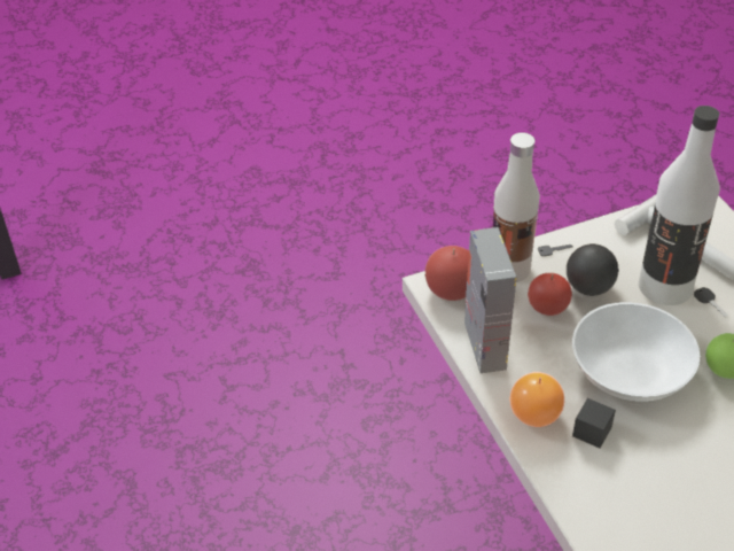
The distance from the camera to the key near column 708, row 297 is 1.58 m.
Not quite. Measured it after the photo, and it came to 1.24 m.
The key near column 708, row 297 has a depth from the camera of 1.24 m.
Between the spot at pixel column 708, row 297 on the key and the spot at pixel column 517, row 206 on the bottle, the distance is 0.24 m.
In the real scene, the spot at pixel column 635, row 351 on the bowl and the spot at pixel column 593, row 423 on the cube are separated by 0.13 m, point to point.
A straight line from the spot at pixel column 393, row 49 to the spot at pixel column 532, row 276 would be 1.28 m long.
